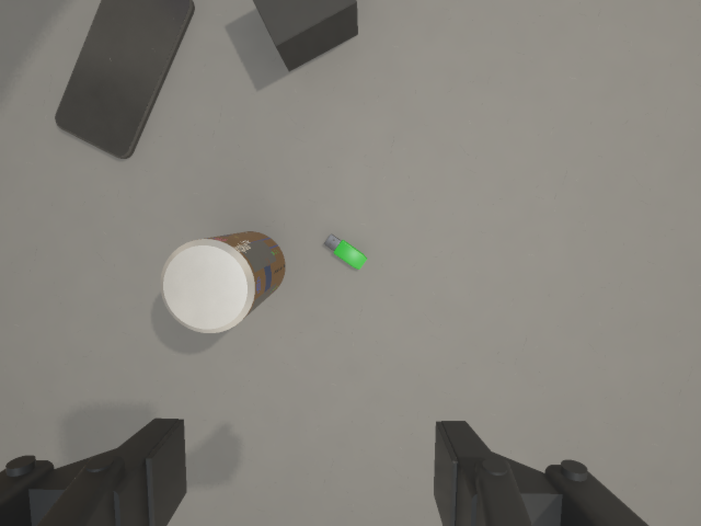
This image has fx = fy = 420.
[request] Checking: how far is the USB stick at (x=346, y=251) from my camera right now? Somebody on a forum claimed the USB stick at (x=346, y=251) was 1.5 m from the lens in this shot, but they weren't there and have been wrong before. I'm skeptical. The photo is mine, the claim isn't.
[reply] ~0.394 m
